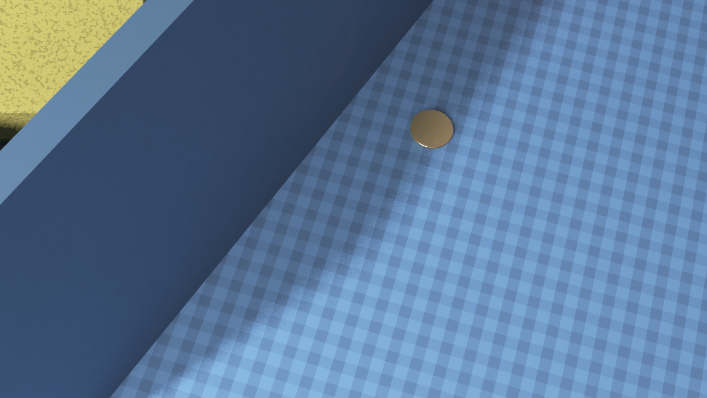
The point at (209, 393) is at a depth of 20.2 in.
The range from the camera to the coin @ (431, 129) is 22.9 in.
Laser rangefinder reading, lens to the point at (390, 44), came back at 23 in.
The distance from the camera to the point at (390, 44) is 23 in.
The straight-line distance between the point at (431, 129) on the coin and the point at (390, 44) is 2.2 in.
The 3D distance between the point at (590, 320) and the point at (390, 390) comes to 4.4 in.
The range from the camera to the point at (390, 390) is 20.1 in.
